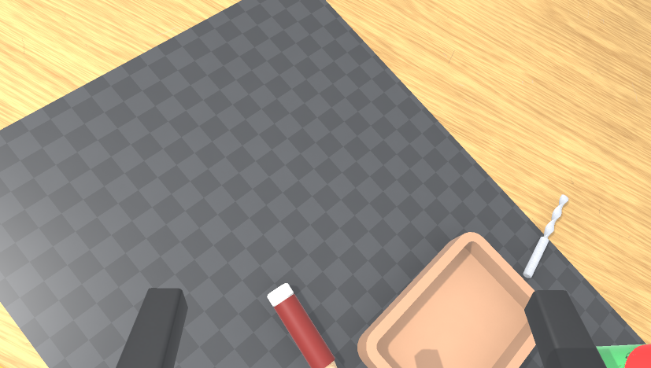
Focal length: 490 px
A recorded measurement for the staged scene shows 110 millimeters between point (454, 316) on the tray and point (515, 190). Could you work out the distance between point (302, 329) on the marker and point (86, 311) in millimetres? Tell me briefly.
I get 121 millimeters.
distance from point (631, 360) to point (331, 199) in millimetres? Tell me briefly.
194 millimeters
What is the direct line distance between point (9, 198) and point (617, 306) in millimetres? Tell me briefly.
406 millimeters
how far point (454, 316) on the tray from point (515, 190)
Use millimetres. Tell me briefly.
It comes to 110 millimeters.
